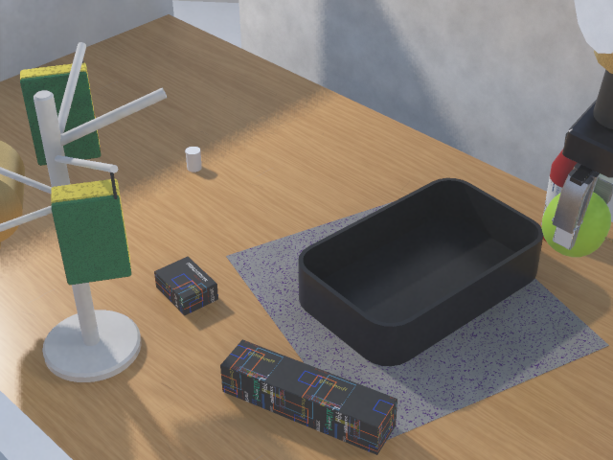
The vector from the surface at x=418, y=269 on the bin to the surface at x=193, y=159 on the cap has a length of 38 centimetres.
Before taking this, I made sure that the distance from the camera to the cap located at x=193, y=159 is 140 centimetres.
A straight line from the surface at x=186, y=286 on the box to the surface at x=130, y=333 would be 9 centimetres long.
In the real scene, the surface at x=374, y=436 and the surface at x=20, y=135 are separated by 80 centimetres, point to point.
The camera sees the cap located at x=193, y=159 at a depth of 140 centimetres.
